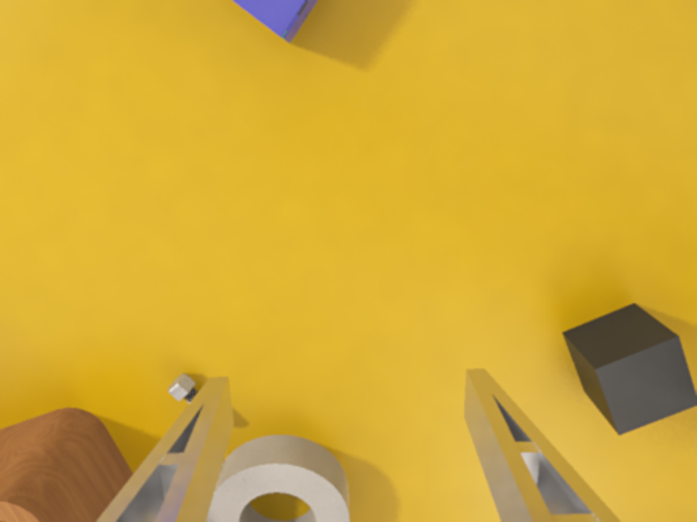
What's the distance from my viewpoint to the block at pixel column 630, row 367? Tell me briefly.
About 0.199 m.
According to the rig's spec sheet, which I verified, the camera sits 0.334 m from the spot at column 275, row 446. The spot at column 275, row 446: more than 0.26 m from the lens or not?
Yep
